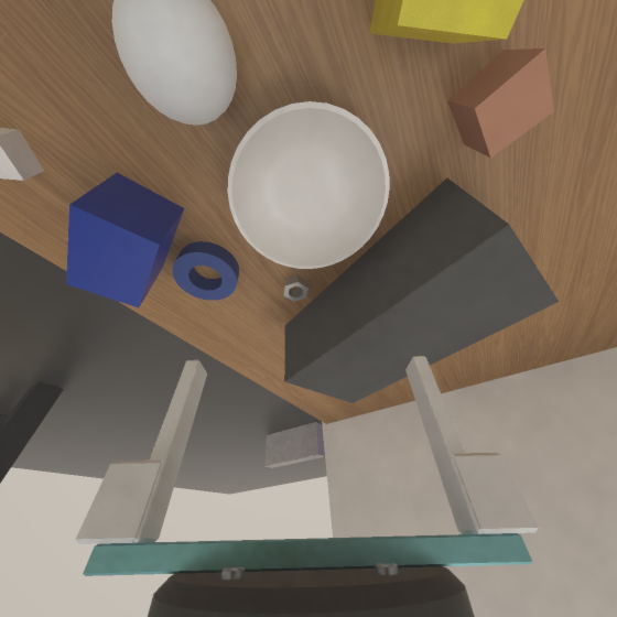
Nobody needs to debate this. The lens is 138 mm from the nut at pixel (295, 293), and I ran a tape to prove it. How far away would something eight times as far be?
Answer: It works out to 1104 mm.
